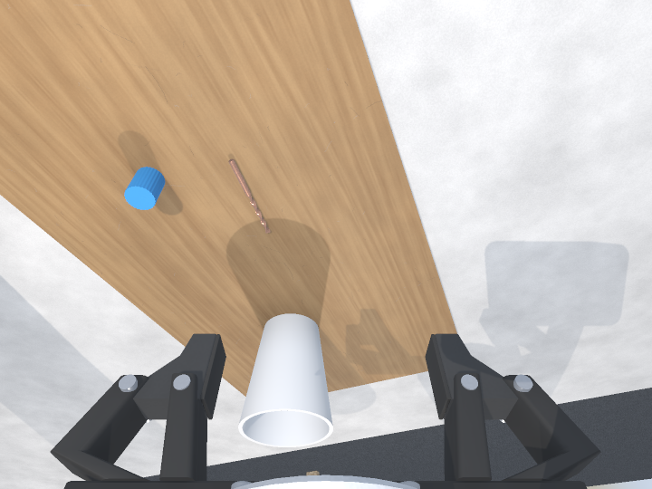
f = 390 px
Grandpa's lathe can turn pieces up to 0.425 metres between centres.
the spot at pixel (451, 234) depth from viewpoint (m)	0.284
